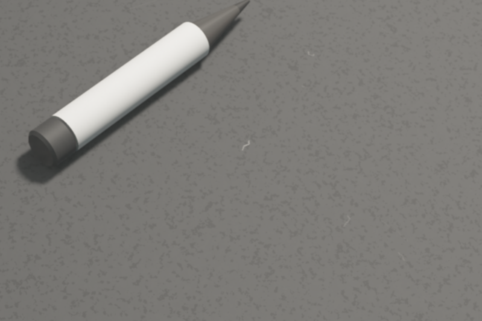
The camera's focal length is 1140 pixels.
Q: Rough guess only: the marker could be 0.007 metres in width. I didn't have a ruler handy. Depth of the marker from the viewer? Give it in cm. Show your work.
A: Actual size: about 1.3 cm
Edge pixels: (130, 61), (153, 93)
Size in pixels = sqrt((153 - 130)^2 + (93 - 61)^2) = 39 px
Depth = focal length * actual size / size in pixels = 1140 * 1.3 / 39 = 38.0 cm
